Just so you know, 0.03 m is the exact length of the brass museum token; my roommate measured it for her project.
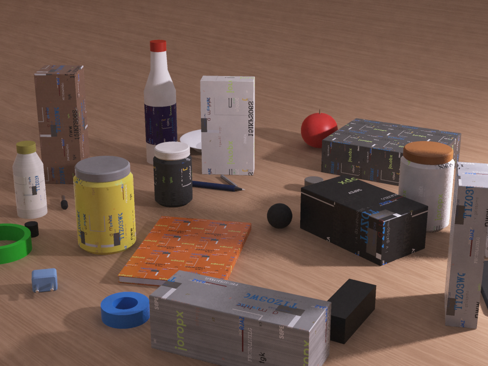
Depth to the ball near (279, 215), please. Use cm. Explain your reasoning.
Physical size ≈ 3.9 cm
Opposite edges: (266, 215), (292, 215)
Size in the image = 292 - 266 = 26 px
Focal length ≈ 840 px
Distance from the camera = focal length · physical size / size in the image = 840 · 3.9 / 26 = 126.0 cm
